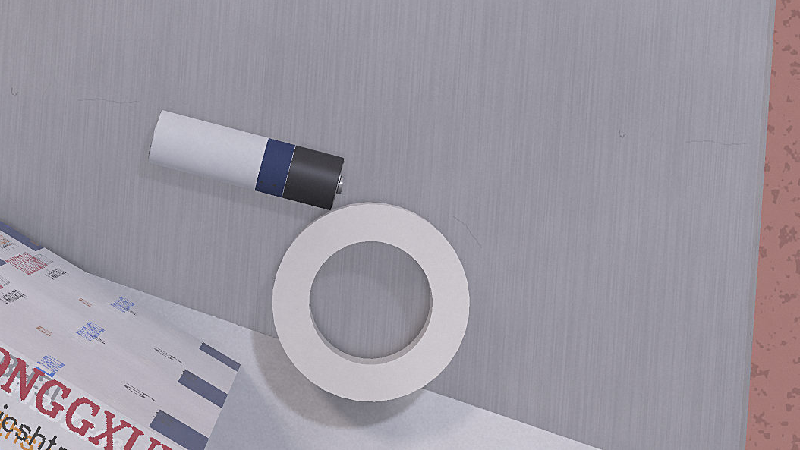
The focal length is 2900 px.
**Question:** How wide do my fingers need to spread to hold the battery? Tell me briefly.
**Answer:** Close to 1.4 centimeters.

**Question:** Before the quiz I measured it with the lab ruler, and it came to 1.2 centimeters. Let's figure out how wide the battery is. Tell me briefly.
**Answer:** 1.2 centimeters wide.

